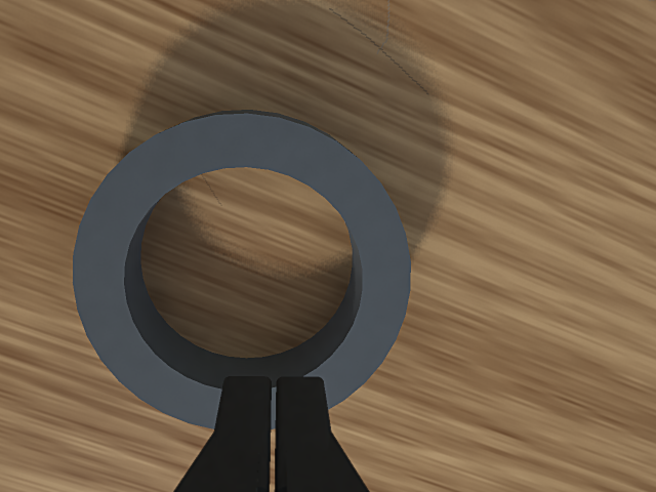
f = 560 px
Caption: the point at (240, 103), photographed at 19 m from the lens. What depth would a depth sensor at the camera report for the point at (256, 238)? 20 cm.
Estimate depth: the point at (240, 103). I think there's been a mix-up: it looks like 18.7 cm, not 19 m.
